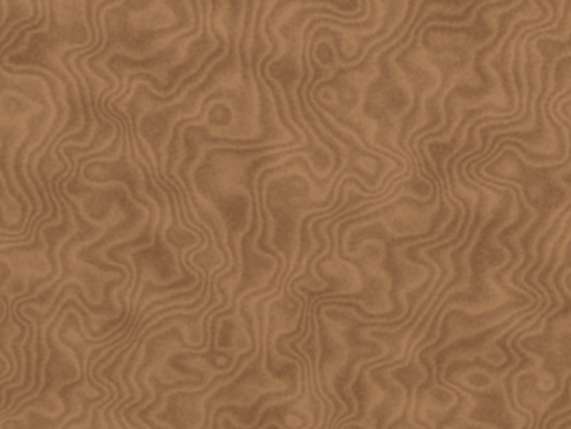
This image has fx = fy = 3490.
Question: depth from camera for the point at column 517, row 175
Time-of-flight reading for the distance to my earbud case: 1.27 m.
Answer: The range from the camera to the point at column 517, row 175 is 1.4 m.

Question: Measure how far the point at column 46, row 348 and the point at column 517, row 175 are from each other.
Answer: Measured point to point, the point at column 46, row 348 and the point at column 517, row 175 are 0.22 m apart.

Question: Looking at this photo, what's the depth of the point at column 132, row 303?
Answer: The distance from the camera to the point at column 132, row 303 is 1.46 m.

